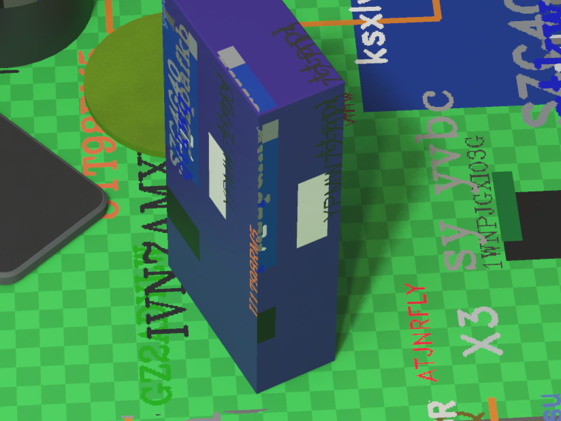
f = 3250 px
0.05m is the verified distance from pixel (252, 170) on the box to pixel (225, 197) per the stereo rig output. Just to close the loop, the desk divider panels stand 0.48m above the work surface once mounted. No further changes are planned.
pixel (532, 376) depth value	1.57m.
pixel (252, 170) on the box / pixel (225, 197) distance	0.05m.
